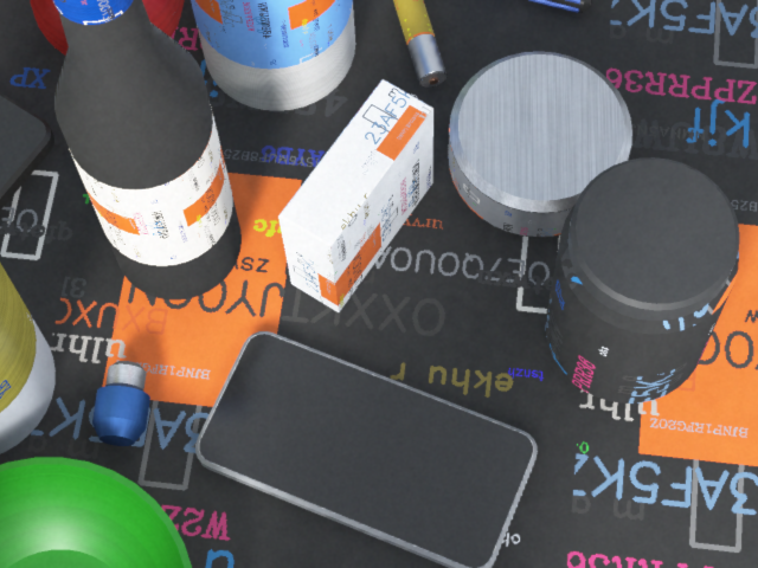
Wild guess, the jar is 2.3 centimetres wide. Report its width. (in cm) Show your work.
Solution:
Depth: about 66.0 cm
Edge pixels: (559, 244), (719, 315)
Apparent size = sqrt((719 - 559)^2 + (315 - 244)^2) = 175 px
Focal length: about 1630 px
Real size = depth * apparent size / focal length = 66.0 * 175 / 1630 = 7.1 cm
